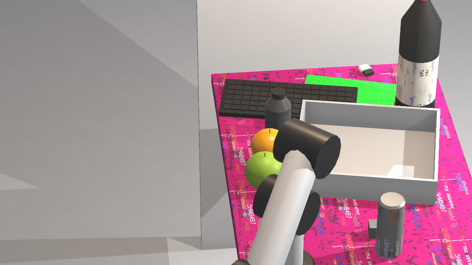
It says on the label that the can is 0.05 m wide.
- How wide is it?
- Based on your figure, 0.05 m.
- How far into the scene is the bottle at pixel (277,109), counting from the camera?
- 3.49 m from the camera.
